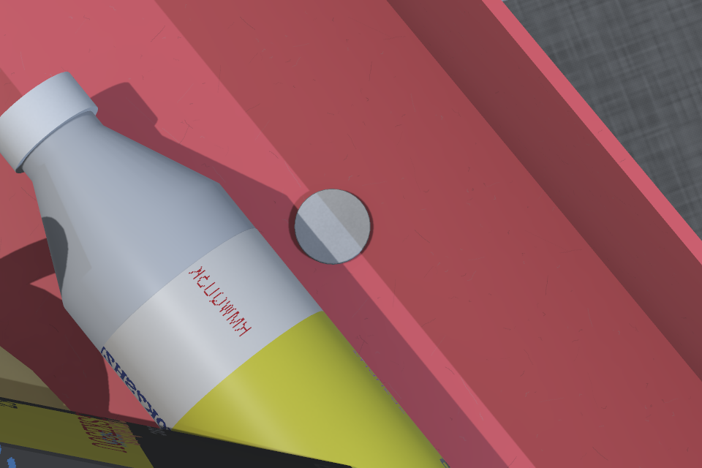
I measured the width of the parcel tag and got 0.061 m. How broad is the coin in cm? 2.2 centimetres
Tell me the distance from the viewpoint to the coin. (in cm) 94.4 centimetres
